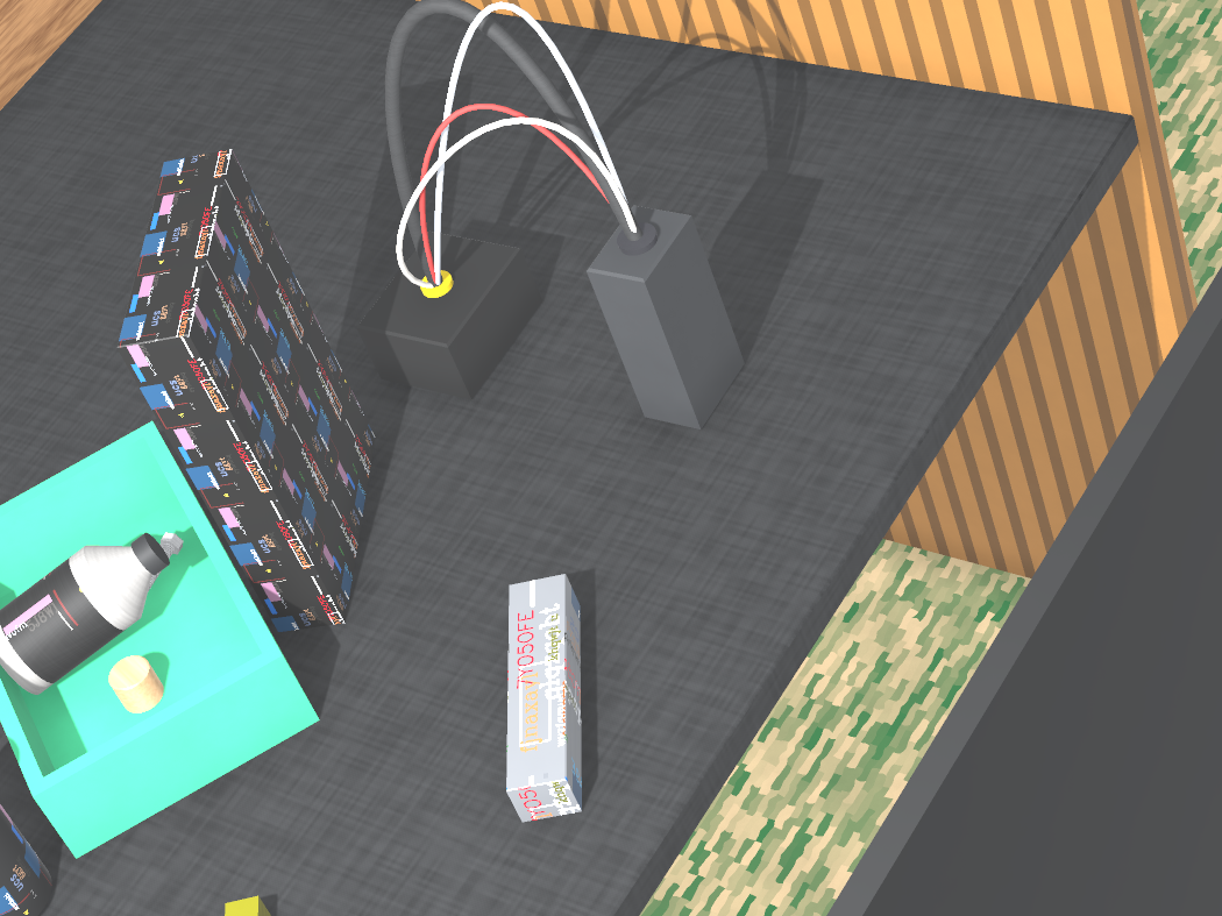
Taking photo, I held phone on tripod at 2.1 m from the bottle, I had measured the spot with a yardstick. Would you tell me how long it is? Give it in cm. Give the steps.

Distance from the camera ≈ 210.0 cm, as given
Endpoints: (1, 665), (160, 546)
Apparent size = √((160 − 1)² + (665 − 546)²) = 199 px
Focal length ≈ 2880 px
True size = distance from the camera × apparent size ÷ focal length = 210.0 × 199 ÷ 2880 = 14.5 cm
